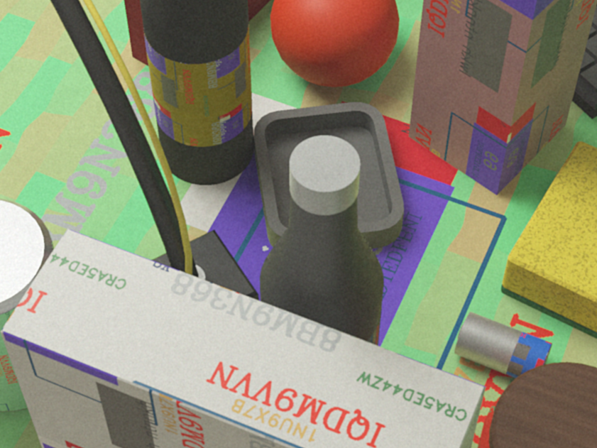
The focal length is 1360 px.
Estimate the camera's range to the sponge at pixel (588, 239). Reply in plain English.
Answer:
Seen from the camera, the sponge at pixel (588, 239) lies at a depth of 78.6 cm.
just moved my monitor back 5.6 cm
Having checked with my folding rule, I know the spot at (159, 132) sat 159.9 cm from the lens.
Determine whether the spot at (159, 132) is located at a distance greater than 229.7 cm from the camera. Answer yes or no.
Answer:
No
